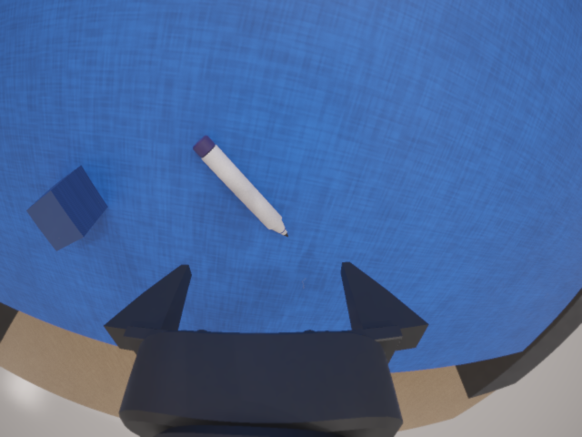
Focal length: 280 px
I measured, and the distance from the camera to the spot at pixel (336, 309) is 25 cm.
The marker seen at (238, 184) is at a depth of 16.2 cm.
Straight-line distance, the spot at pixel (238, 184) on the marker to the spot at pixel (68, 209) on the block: 11.2 cm.
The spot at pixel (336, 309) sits 25 cm from the camera.
